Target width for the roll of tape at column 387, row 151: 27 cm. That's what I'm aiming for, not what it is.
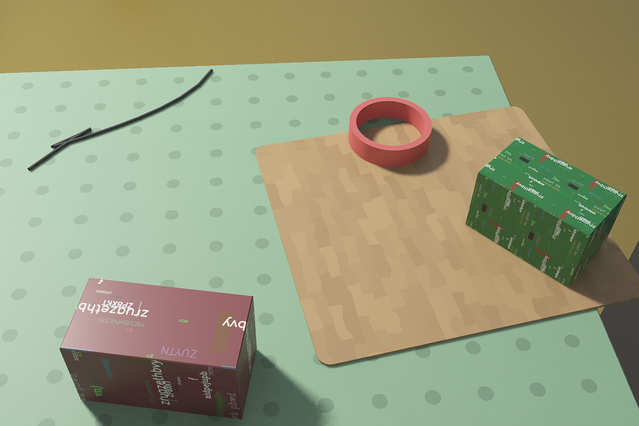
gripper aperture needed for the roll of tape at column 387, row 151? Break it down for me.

Distance from the camera ~ 80.8 cm
Endpoints: (349, 128), (430, 135)
Apparent size = sqrt((430 - 349)**2 + (135 - 128)**2) = 81 px
Focal length ~ 740 px
True size = distance from the camera * apparent size / focal length = 80.8 * 81 / 740 = 8.8 cm
